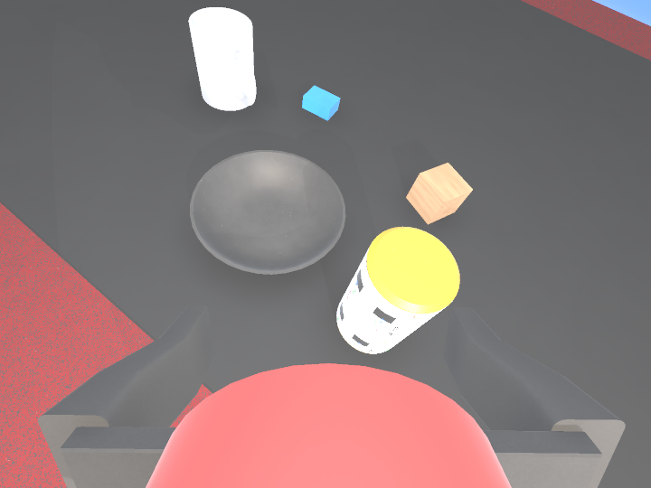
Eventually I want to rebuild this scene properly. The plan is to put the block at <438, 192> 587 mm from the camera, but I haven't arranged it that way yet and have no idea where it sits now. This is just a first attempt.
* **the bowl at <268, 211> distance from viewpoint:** 370 mm
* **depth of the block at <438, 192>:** 368 mm
